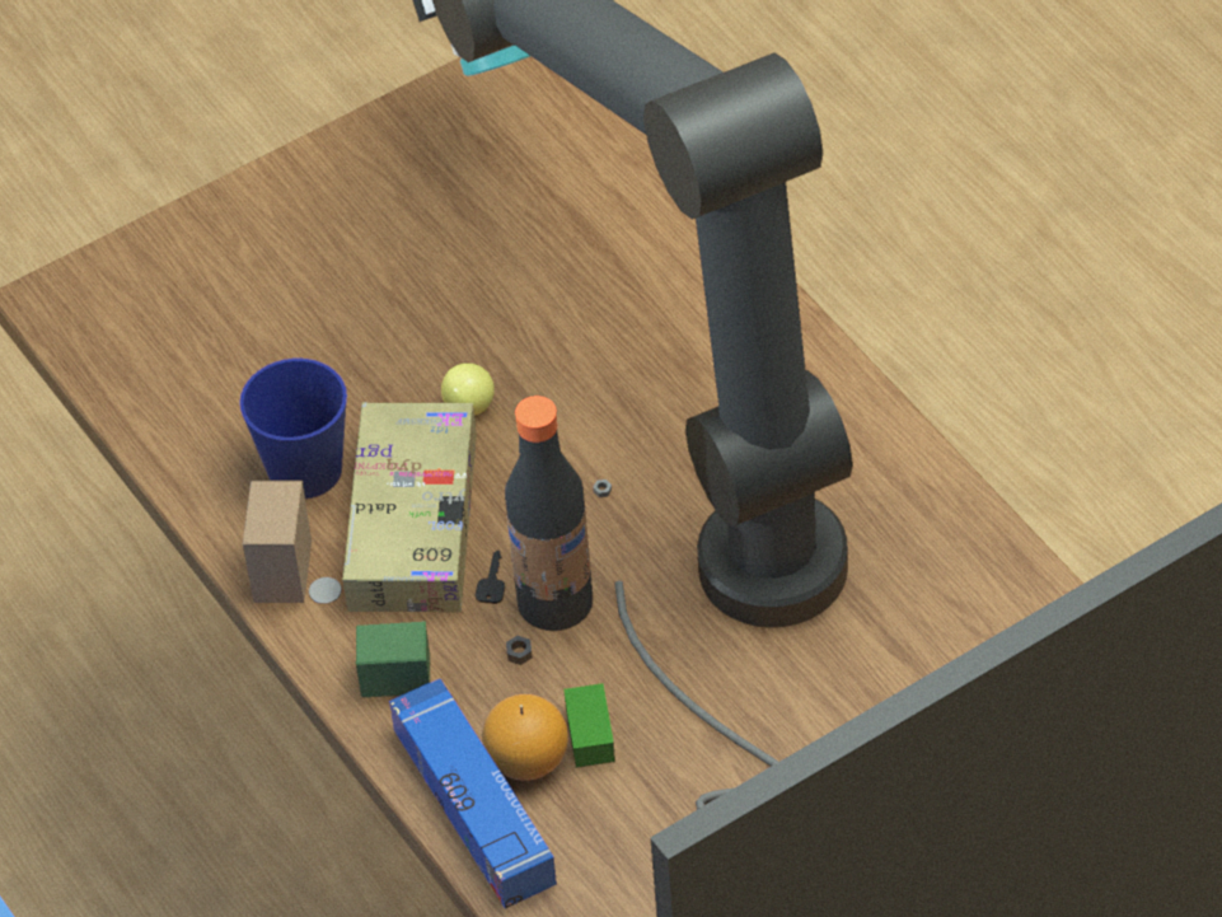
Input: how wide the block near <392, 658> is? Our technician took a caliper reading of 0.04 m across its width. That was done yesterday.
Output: 0.04 m
